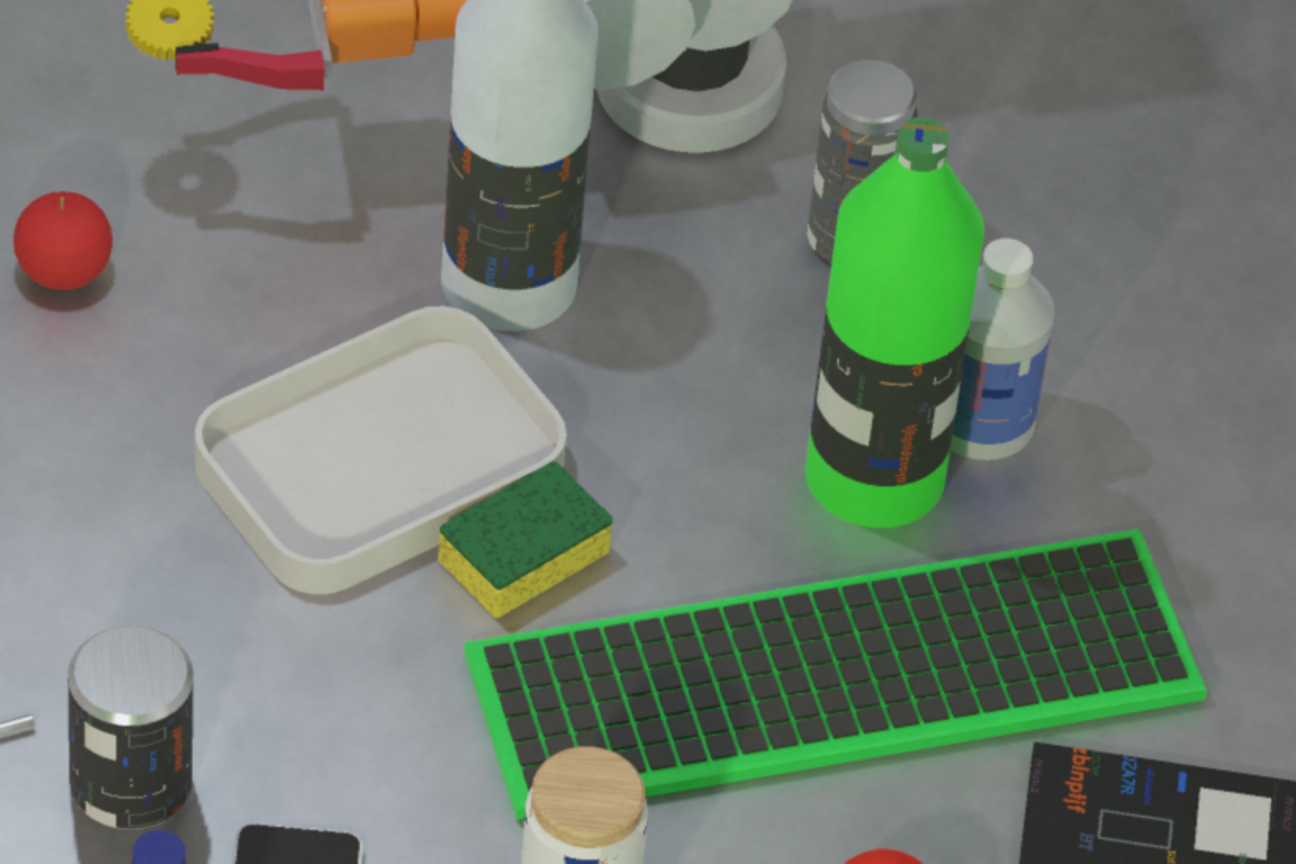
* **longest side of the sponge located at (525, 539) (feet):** 0.3
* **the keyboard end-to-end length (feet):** 1.4
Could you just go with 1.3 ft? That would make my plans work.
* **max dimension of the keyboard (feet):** 1.4
